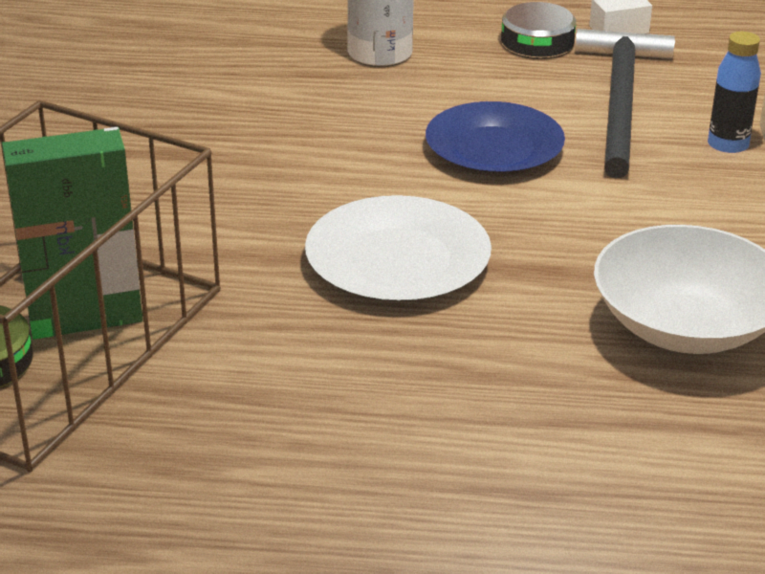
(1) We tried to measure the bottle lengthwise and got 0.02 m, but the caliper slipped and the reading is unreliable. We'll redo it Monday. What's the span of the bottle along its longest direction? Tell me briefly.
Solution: Roughly 0.13 m.
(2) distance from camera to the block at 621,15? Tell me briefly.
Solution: The block at 621,15 sits about 1.79 m away.
